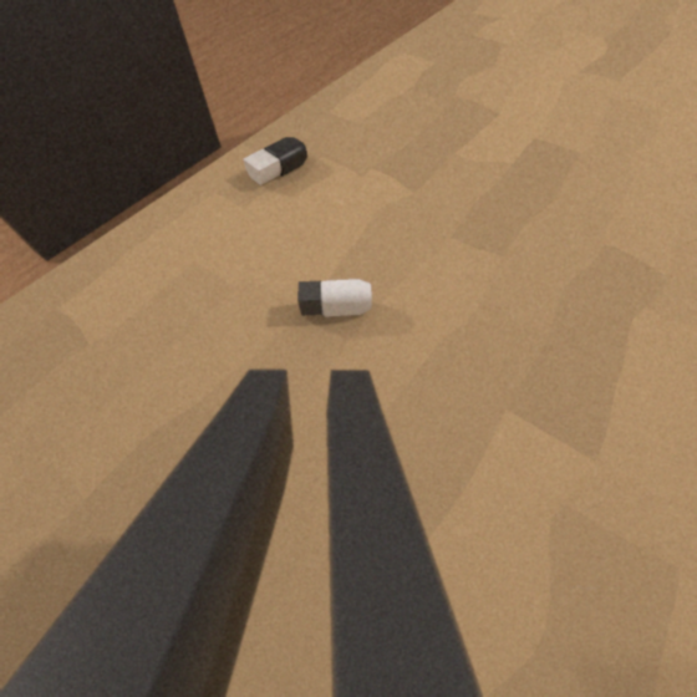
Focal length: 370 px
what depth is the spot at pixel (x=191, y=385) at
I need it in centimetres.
18 cm

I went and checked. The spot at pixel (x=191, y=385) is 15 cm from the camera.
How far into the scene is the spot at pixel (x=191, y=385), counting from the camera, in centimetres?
15 cm

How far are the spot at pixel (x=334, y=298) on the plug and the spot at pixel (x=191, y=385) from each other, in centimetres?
7 cm

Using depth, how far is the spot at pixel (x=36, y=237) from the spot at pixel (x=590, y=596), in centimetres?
136 cm

